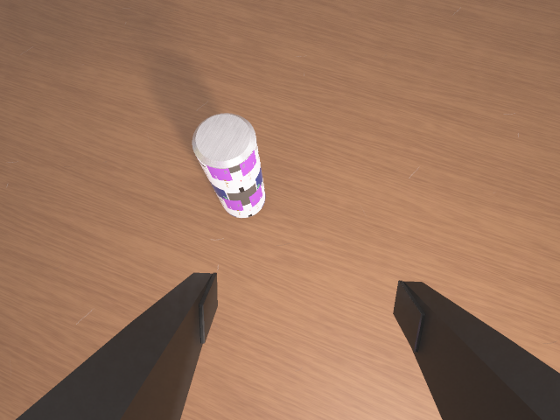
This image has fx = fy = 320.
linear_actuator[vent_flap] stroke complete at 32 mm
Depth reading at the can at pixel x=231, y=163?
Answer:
252 mm
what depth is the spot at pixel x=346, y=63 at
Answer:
452 mm
